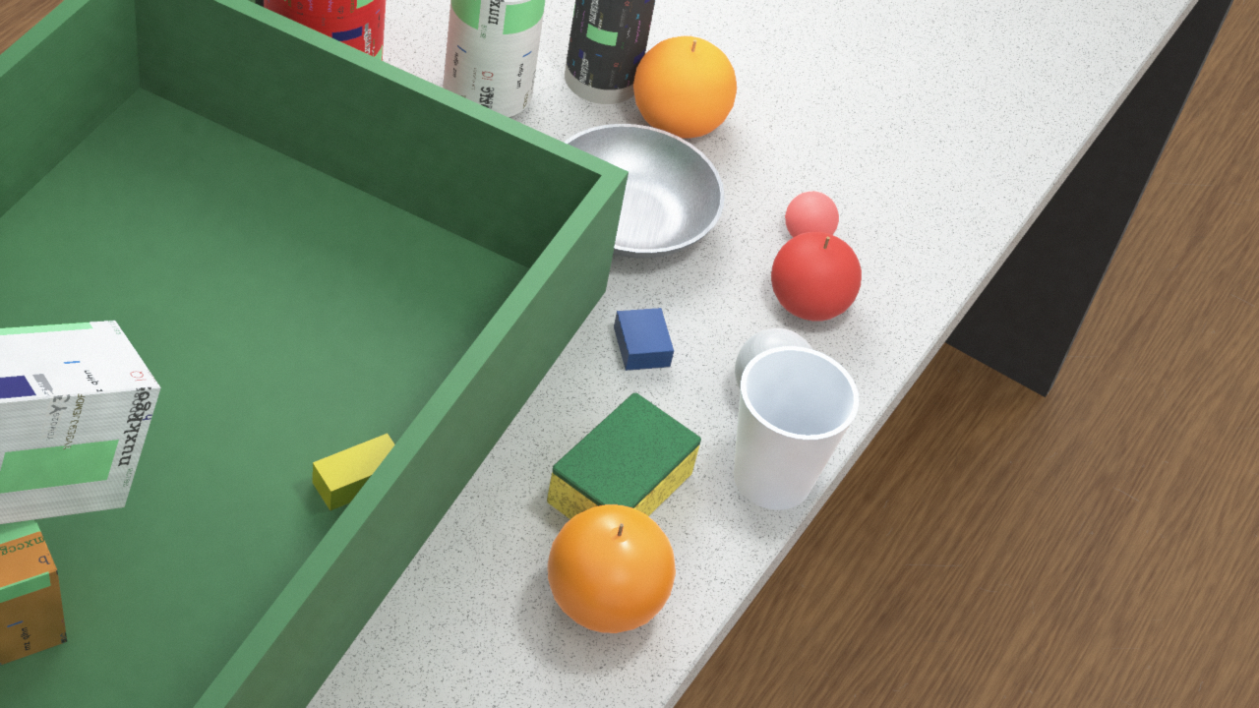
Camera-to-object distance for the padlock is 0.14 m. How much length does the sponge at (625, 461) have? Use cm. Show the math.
Depth ≈ 128.8 cm
Edges: (571, 518), (675, 420)
Size in the image = √((675 - 571)² + (518 - 420)²) = 143 px
Focal length ≈ 1990 px
Real size = depth × size in the image / focal length = 128.8 × 143 / 1990 = 9.3 cm
